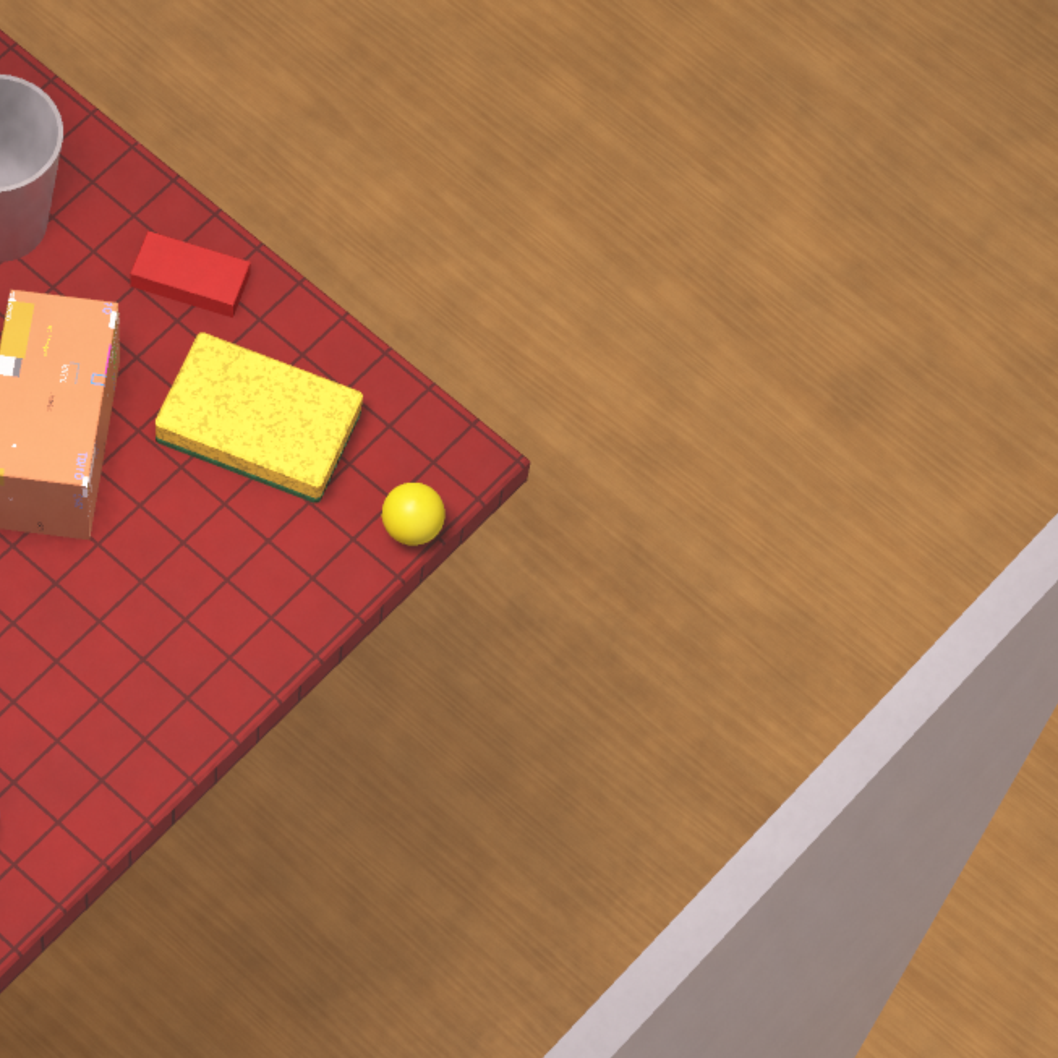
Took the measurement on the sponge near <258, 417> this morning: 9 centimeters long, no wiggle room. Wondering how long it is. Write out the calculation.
Real size ≈ 9.0 cm (your figure)
So the length is 9.0 cm.
